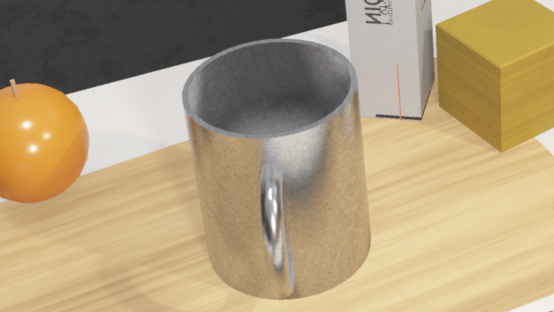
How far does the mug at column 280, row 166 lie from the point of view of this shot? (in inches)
24.8 in

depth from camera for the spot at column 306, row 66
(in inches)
27.1 in

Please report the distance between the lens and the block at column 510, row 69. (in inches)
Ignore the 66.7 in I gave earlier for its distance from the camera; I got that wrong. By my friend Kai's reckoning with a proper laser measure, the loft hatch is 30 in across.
28.5 in

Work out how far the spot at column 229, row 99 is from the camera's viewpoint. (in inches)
27.4 in

